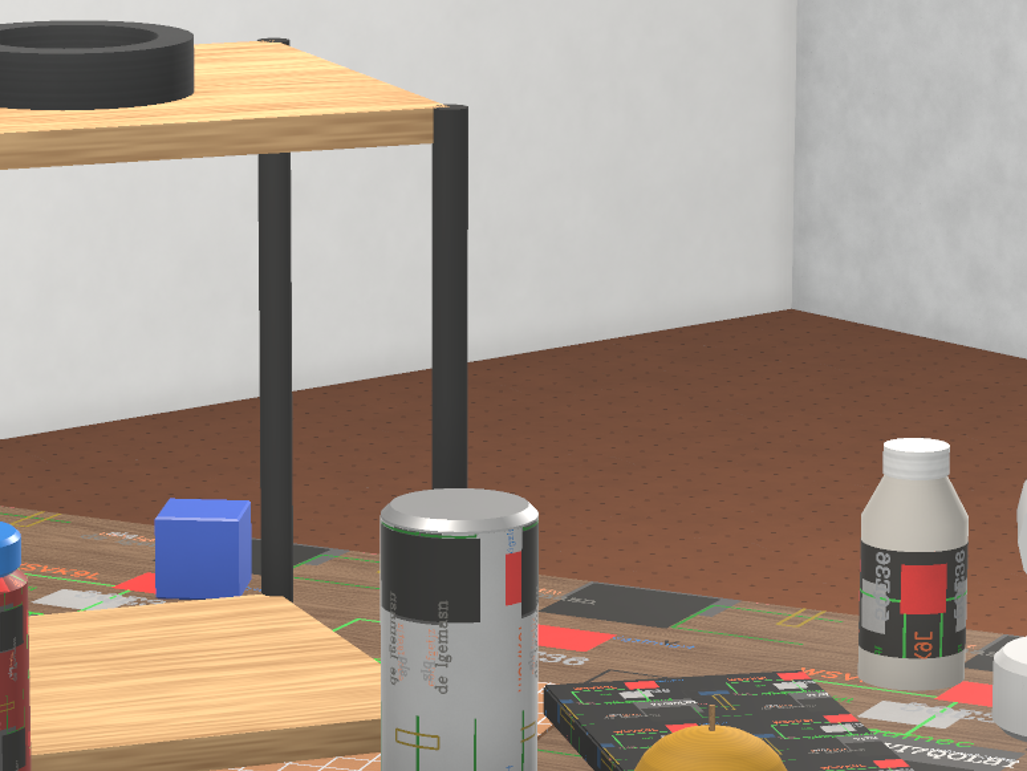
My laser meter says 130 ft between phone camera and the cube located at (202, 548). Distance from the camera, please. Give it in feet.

I think there's been a mix-up: it looks like 7.7 ft, not 130 ft.

